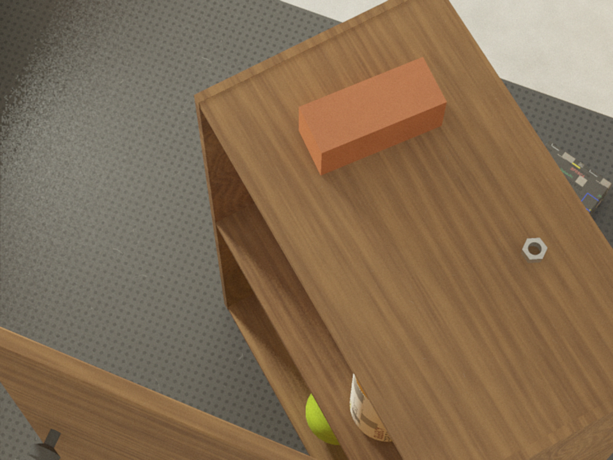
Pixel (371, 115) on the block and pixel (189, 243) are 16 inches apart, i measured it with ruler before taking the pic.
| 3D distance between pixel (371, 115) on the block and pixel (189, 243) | 16 inches. |
